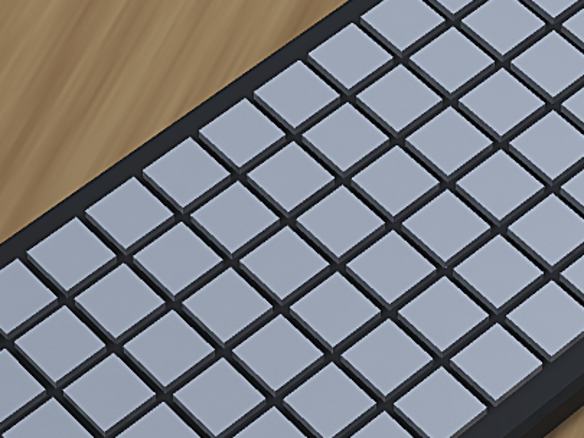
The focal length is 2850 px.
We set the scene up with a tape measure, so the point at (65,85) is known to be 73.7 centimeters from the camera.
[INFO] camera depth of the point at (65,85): 73.7 centimeters
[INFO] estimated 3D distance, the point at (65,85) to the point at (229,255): 7.9 centimeters
